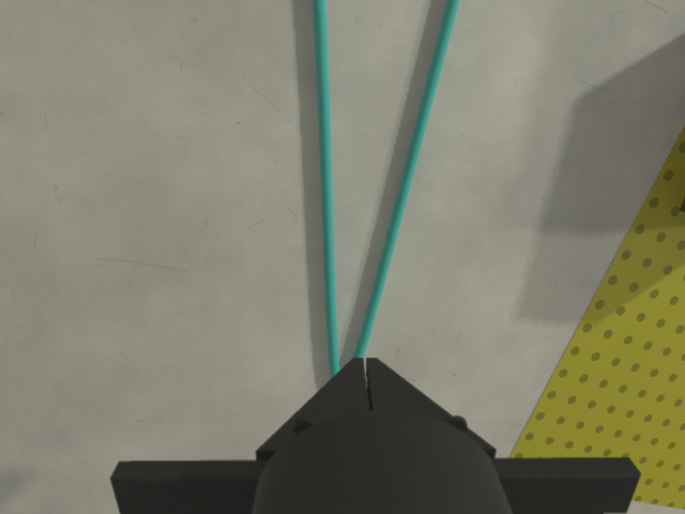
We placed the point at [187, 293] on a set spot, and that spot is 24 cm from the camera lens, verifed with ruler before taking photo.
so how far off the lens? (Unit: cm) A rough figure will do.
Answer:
24 cm
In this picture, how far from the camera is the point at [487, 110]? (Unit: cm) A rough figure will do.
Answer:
roughly 24 cm
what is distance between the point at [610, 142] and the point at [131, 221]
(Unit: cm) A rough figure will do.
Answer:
roughly 26 cm
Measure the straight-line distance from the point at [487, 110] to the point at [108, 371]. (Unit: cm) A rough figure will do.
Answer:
roughly 24 cm
